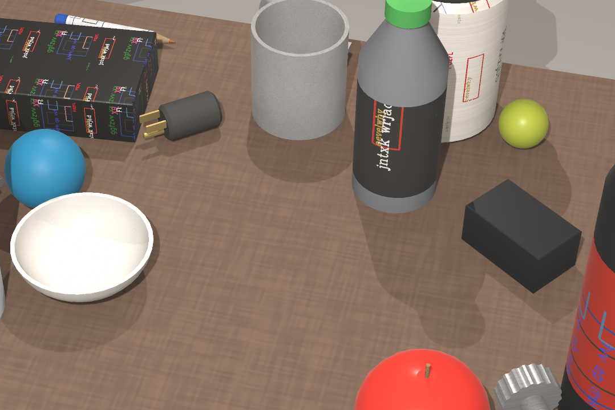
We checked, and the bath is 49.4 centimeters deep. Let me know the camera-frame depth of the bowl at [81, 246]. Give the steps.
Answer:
Physical span ≈ 9.4 cm
Opposite edges: (10, 247), (152, 247)
Span in pixels = 152 − 10 = 142 px
Focal length ≈ 1520 px
Depth = focal length × physical span / span in pixels = 1520 × 9.4 / 142 = 100.6 cm
